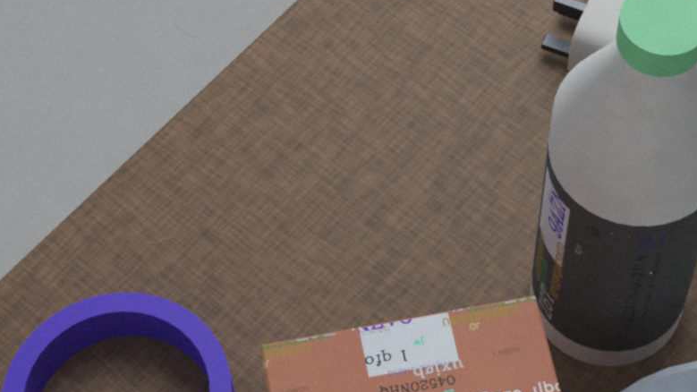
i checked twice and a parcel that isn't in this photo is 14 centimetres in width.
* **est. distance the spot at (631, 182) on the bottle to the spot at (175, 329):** 22 centimetres.
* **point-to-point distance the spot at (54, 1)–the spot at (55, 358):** 132 centimetres.
